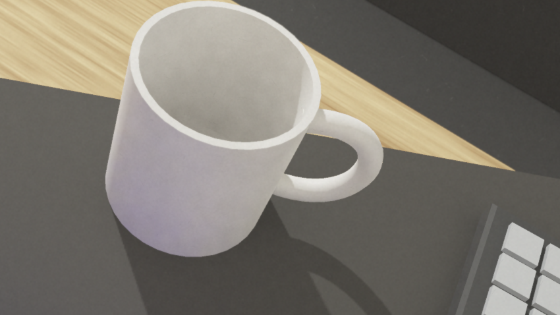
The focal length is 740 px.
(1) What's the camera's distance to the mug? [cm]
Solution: The mug has a depth from the camera of 32.7 cm.
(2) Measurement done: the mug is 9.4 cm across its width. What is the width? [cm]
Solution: In reality, the mug is 9.4 cm wide.
